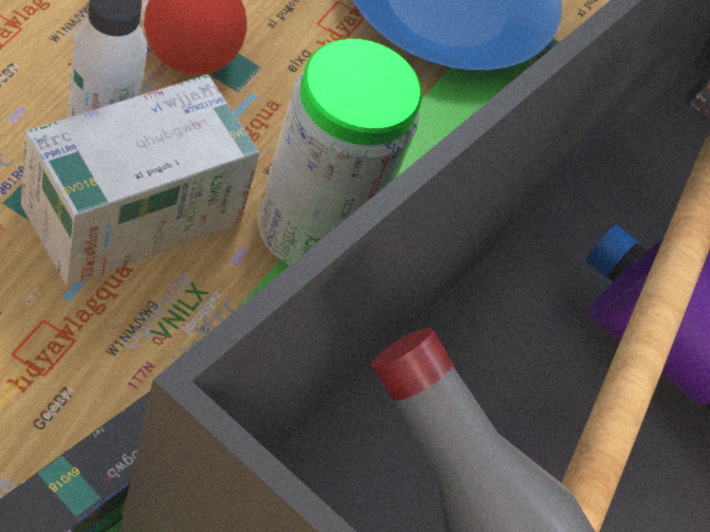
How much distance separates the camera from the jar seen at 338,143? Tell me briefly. Its depth is about 31.1 inches.
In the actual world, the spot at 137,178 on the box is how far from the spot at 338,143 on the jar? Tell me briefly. Around 4.7 inches.
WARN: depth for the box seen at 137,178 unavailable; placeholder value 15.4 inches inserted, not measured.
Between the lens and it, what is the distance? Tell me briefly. Approximately 32.1 inches.
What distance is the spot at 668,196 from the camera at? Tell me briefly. I'd say 39.2 inches.
